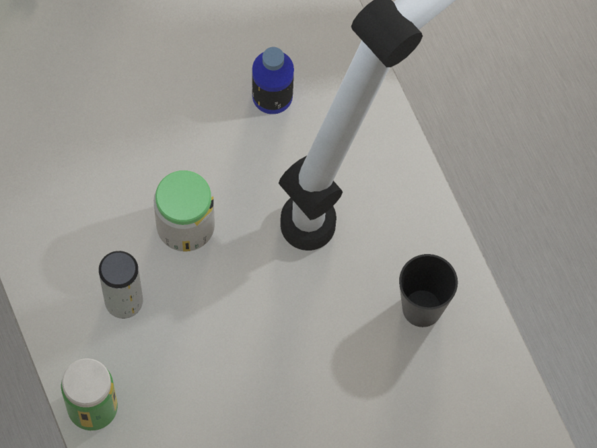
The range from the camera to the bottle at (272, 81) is 2.9 meters.
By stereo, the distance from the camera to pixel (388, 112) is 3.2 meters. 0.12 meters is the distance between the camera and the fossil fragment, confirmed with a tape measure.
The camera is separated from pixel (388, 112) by 3.2 meters.
